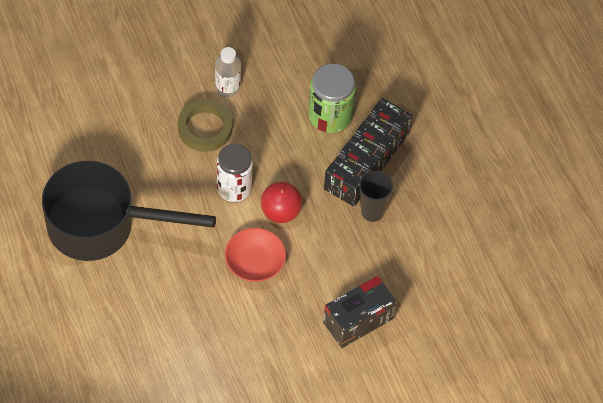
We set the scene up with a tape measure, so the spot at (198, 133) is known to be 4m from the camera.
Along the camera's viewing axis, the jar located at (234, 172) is 3.8m out.
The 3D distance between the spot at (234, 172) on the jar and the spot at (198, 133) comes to 0.2m.
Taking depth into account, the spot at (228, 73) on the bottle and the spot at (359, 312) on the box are 0.5m apart.
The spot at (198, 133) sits 4m from the camera.
